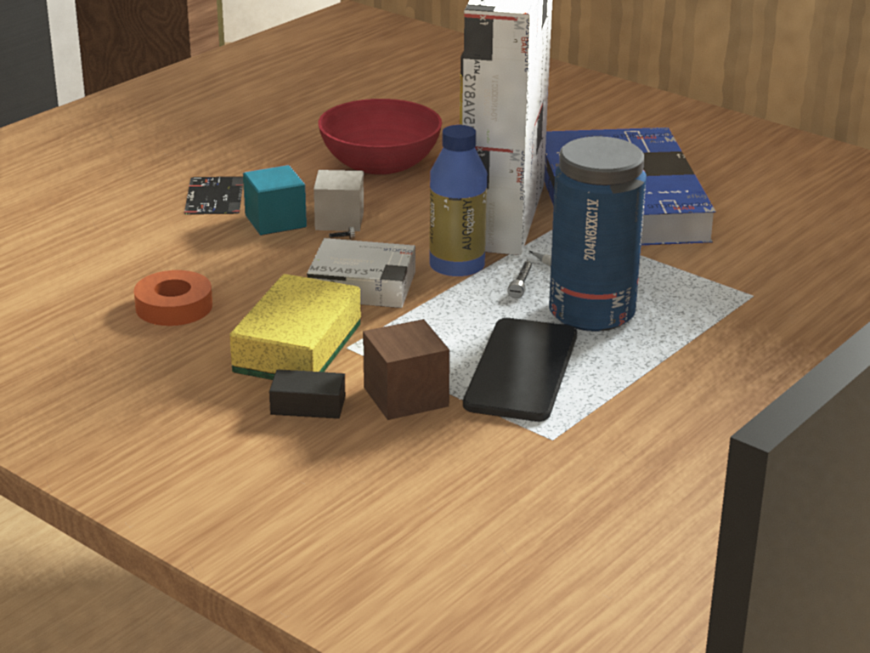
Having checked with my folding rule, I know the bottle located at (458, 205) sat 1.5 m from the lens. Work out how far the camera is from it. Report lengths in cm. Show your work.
Depth ≈ 150.0 cm (your figure)
No estimate is needed, so the answer is 150.0 cm.
